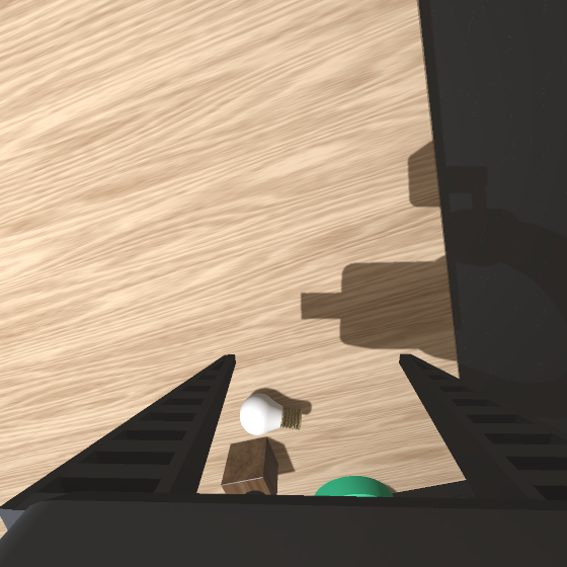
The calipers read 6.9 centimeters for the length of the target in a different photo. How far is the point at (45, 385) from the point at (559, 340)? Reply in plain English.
The distance from the point at (45, 385) to the point at (559, 340) is 178 centimeters.

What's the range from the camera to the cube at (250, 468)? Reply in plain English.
The distance from the camera to the cube at (250, 468) is 22 centimeters.

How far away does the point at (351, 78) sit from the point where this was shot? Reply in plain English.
In camera coordinates, the point at (351, 78) has a depth of 15.1 centimeters.

